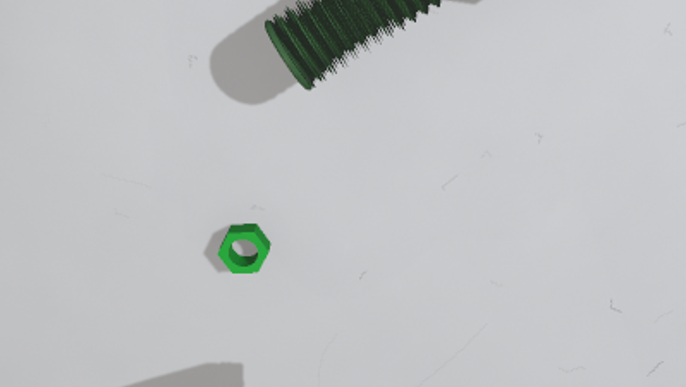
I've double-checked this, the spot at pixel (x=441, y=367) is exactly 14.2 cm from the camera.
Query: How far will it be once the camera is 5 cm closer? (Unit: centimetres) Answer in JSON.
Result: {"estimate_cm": 9.2}
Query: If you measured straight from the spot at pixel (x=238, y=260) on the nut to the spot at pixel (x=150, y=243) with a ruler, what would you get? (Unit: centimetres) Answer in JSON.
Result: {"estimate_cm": 2}
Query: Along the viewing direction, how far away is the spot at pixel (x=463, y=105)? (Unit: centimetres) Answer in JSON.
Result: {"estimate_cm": 12.1}
